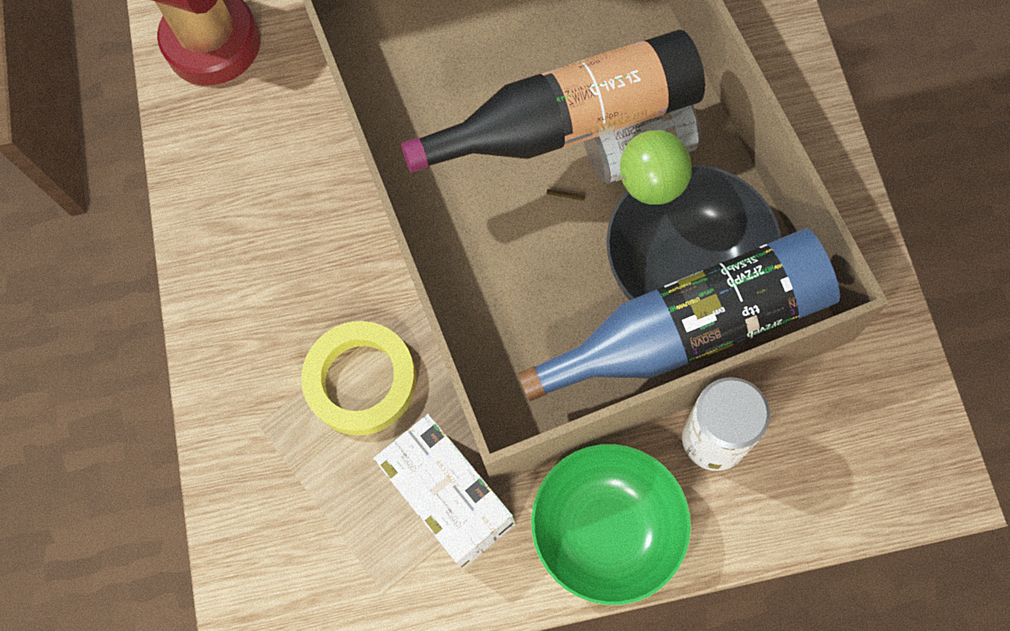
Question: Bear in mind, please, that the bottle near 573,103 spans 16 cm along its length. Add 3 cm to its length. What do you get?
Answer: That comes to 19 cm.

